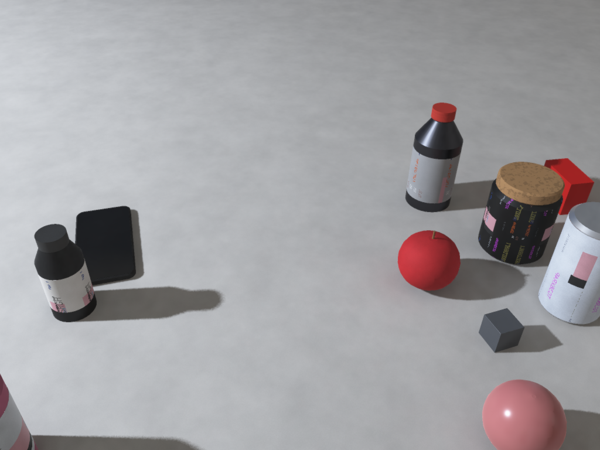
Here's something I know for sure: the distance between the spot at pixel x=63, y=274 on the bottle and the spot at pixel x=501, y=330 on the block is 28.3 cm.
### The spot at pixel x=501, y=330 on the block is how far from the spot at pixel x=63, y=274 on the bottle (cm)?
28.3 centimetres

